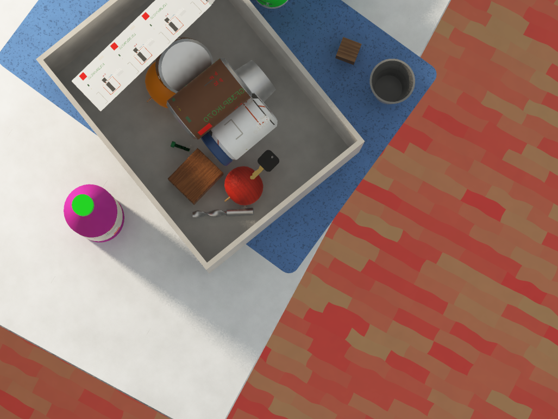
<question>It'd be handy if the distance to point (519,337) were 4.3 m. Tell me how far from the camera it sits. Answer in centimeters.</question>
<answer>393</answer>
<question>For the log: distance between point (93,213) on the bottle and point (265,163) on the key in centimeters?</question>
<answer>32</answer>
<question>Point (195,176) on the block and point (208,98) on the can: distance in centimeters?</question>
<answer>18</answer>
